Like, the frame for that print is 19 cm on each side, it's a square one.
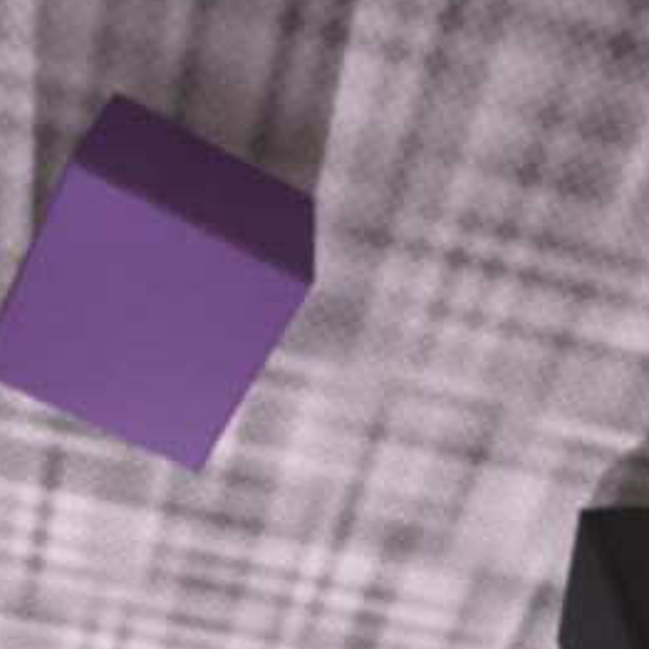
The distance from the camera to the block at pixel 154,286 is 12.4 cm.
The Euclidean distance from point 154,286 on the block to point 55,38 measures 4.1 cm.
